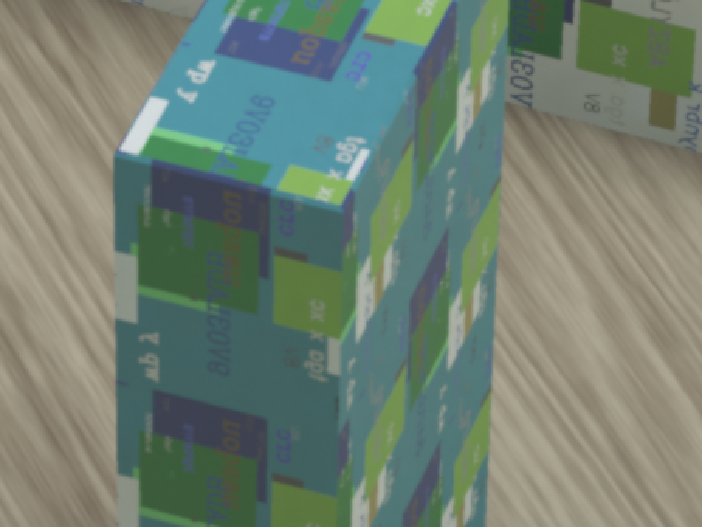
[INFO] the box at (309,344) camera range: 101 cm
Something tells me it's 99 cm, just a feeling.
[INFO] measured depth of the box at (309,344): 101 cm
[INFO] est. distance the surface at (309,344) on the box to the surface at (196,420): 3 cm
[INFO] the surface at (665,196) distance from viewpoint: 124 cm
